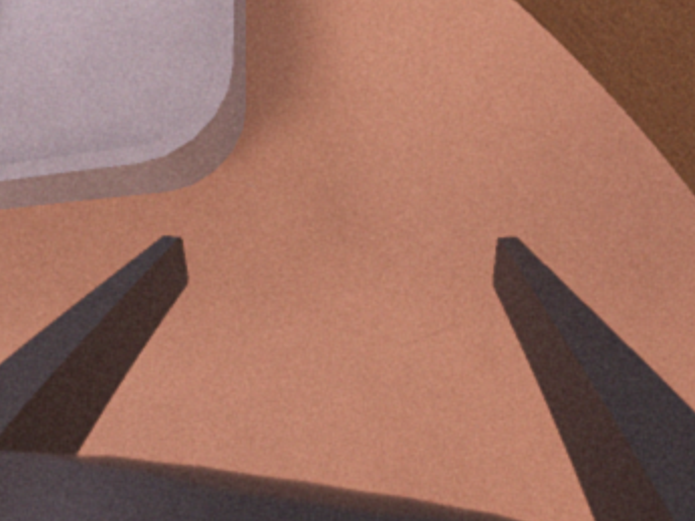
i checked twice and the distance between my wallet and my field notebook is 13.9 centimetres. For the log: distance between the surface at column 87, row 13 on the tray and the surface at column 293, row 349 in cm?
around 22 centimetres

